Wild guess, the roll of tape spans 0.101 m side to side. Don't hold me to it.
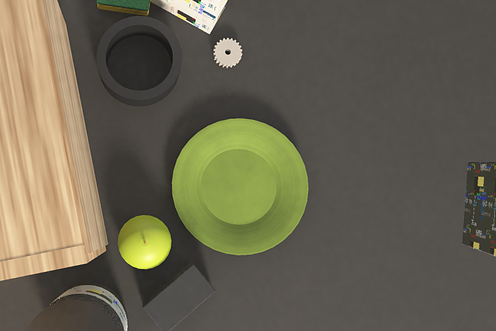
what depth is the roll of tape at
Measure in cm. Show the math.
Actual size ~ 9.5 cm
Edges: (97, 61), (181, 61)
Size in pixels = 181 - 97 = 84 px
Focal length ~ 790 px
Depth = focal length * actual size / size in pixels = 790 * 9.5 / 84 = 89.3 cm
